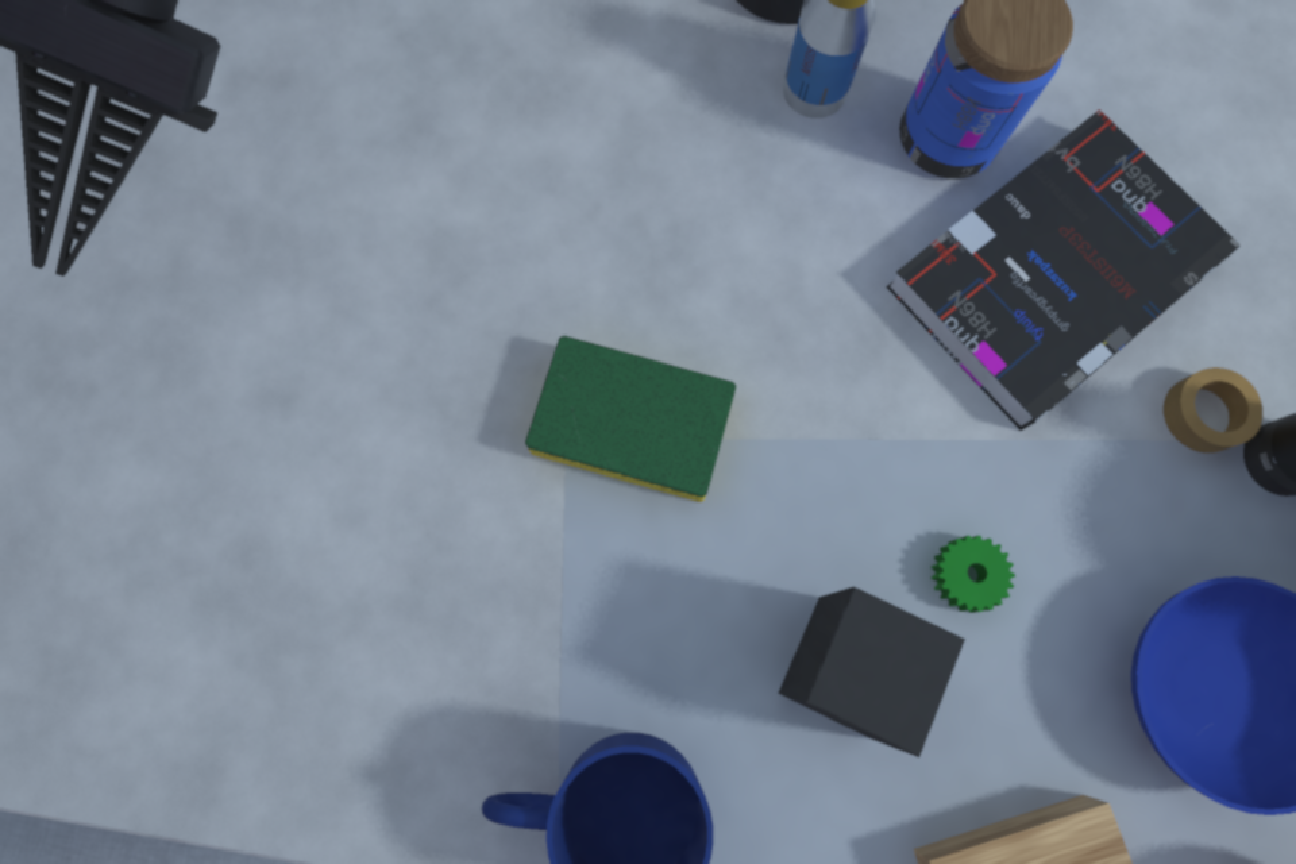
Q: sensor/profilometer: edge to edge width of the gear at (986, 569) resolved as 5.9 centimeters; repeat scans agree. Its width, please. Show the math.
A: True size = 5.9 cm (as stated)
Answer: 5.9 cm
